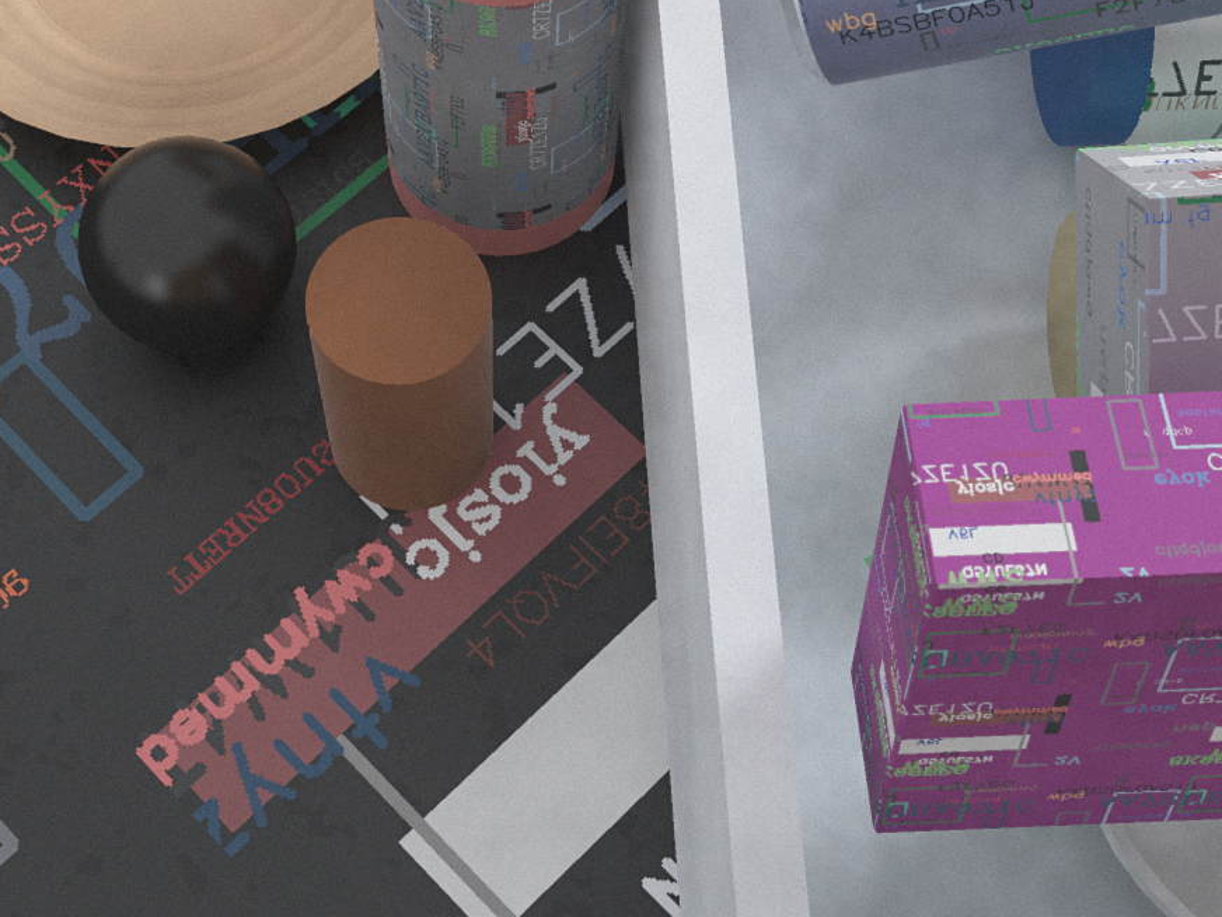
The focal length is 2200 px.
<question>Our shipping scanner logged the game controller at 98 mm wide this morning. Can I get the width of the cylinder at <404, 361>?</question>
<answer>42 mm</answer>
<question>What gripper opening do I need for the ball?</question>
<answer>55 mm</answer>
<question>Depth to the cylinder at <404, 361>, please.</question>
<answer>504 mm</answer>
